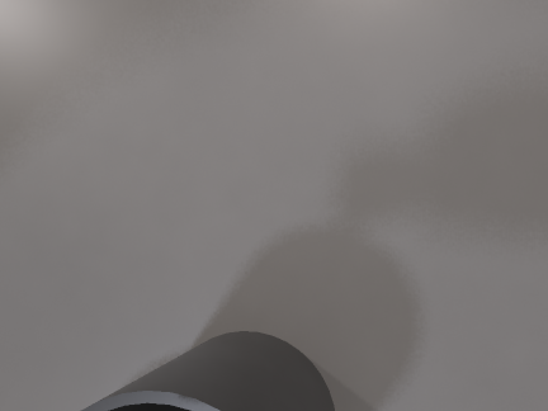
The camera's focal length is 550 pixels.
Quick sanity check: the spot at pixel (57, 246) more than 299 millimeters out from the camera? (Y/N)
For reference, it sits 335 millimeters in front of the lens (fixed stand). Y
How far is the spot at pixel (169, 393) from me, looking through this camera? 185 millimeters
